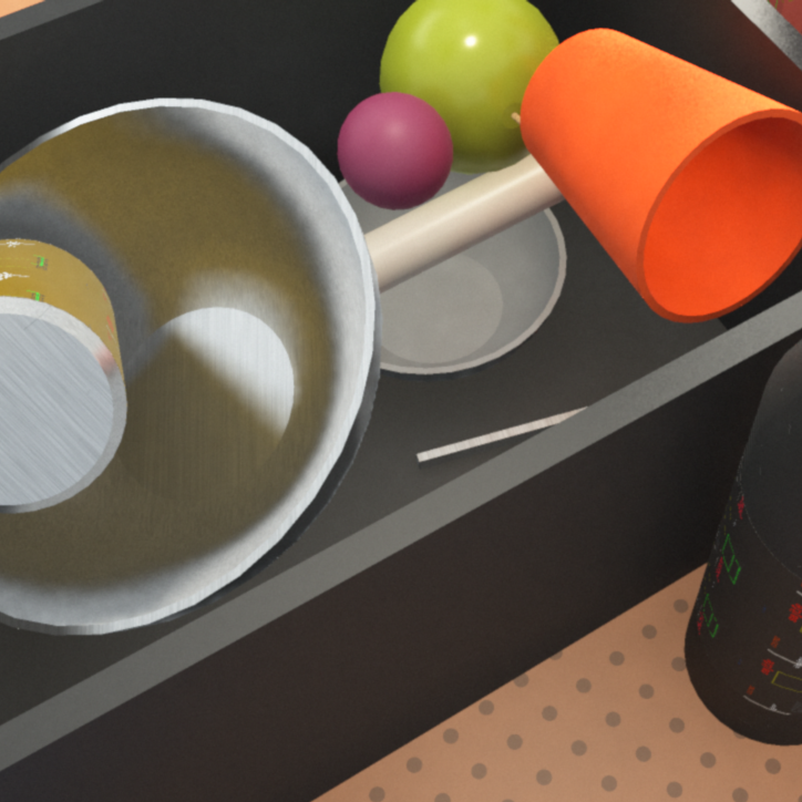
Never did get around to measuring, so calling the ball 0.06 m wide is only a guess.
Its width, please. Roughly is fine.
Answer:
Around 0.04 m
